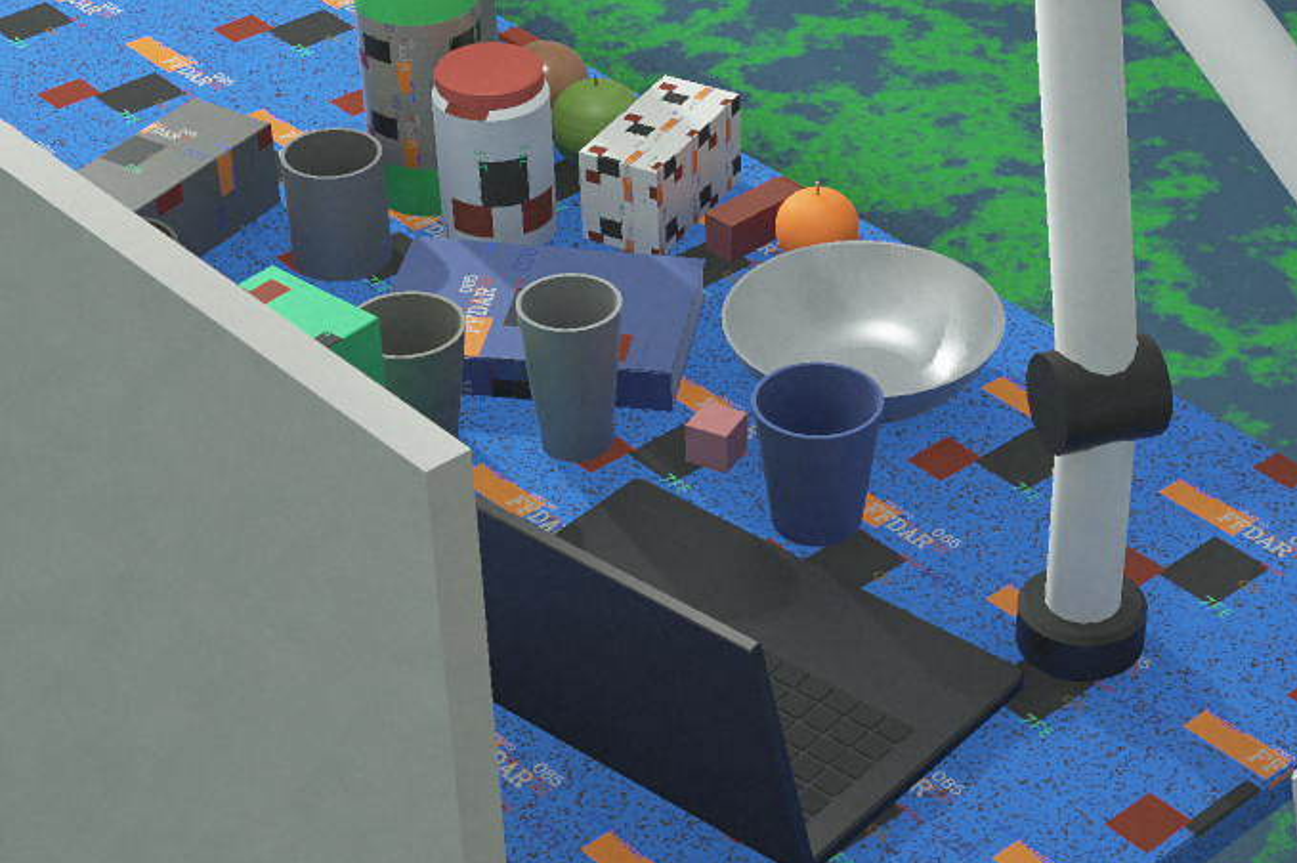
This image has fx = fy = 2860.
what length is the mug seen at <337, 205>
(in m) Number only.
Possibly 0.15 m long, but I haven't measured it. 0.11
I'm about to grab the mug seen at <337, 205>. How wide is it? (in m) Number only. 0.07
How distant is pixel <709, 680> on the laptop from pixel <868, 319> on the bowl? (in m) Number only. 0.56
